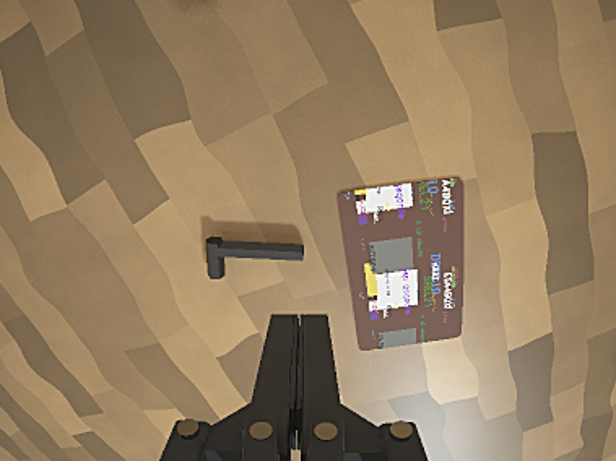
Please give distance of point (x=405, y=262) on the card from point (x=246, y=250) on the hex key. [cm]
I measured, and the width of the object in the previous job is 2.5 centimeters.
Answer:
approx. 7.1 centimeters
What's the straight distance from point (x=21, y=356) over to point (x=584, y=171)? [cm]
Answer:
approx. 32.8 centimeters
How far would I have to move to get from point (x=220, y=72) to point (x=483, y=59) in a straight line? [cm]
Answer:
approx. 10.1 centimeters
